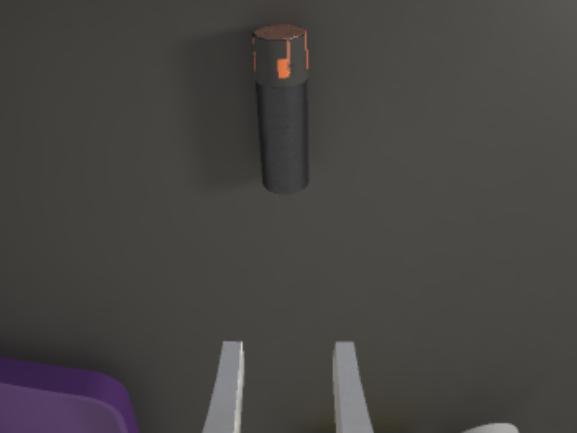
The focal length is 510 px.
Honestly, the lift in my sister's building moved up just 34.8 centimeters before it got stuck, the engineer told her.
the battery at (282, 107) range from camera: 19.4 centimeters
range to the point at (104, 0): 18.3 centimeters
